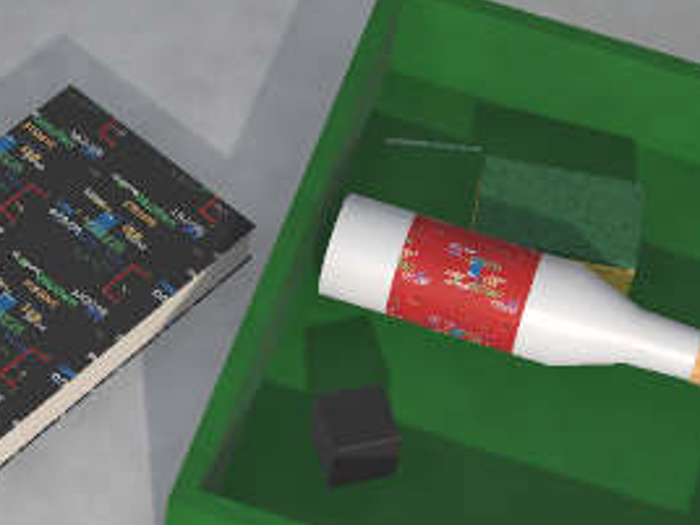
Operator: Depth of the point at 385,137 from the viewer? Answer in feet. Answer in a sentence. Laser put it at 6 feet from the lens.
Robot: The camera sees the point at 385,137 at a depth of 6 feet.
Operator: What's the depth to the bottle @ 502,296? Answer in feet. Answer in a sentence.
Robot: Measured from the camera, the bottle @ 502,296 is 5.6 feet away.
